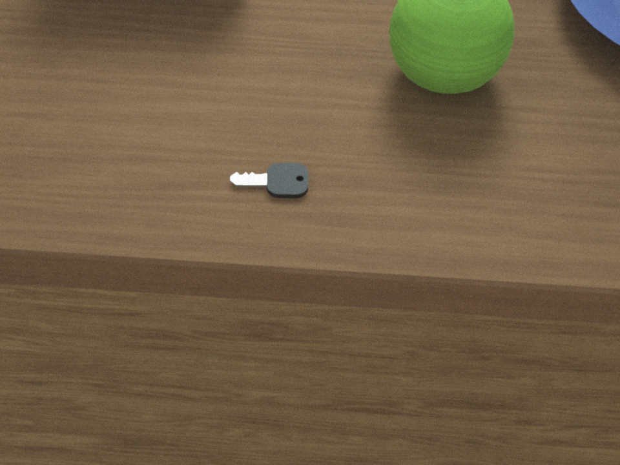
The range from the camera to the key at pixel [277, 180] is 44.5 cm.
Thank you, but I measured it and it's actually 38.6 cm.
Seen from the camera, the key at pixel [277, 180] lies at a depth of 38.6 cm.
